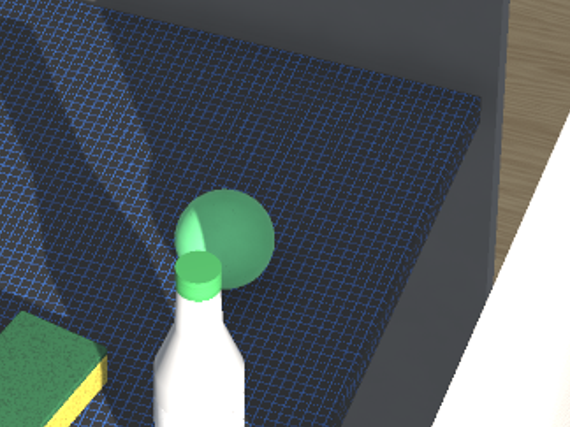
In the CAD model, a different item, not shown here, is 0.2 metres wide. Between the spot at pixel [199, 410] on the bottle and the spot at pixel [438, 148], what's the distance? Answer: 0.44 metres
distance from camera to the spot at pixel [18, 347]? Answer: 3.18 metres
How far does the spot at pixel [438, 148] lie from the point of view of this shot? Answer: 3.37 metres
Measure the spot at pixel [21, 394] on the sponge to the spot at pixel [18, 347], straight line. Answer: 0.05 metres
